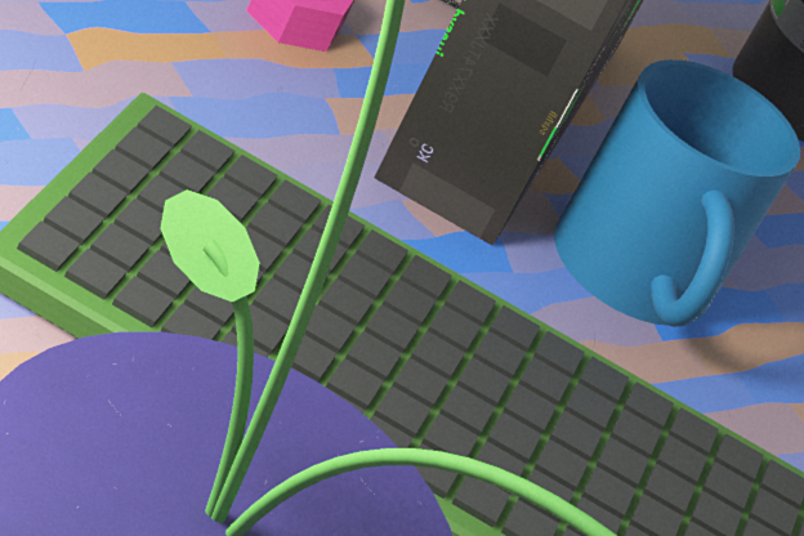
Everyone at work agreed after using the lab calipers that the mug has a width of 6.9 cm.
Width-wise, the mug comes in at 6.9 cm.
